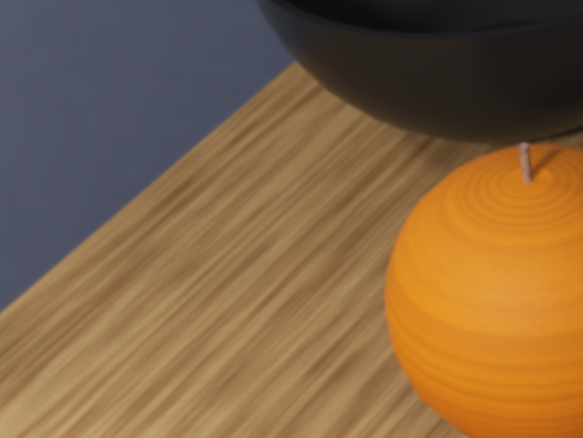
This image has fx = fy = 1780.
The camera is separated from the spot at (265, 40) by 1.189 metres.
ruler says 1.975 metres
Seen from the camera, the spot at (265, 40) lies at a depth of 1.975 metres.
